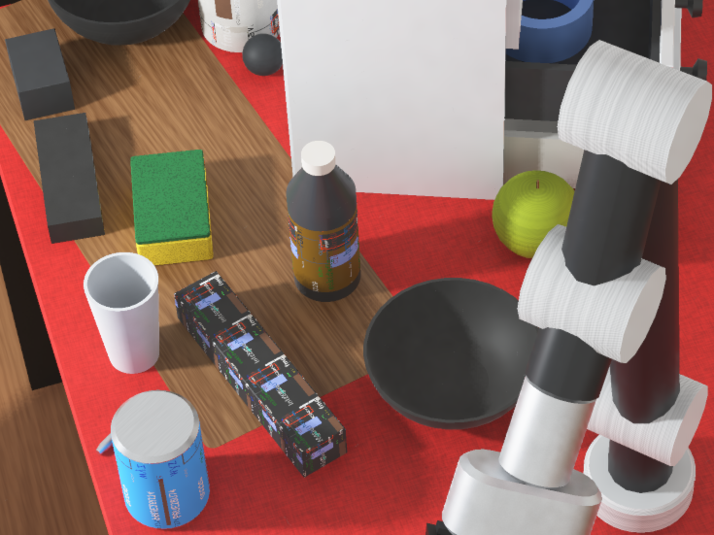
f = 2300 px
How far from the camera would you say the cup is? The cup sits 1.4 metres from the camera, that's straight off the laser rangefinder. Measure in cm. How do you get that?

Depth = 140.0 cm (your figure)
So the depth is 140.0 cm.
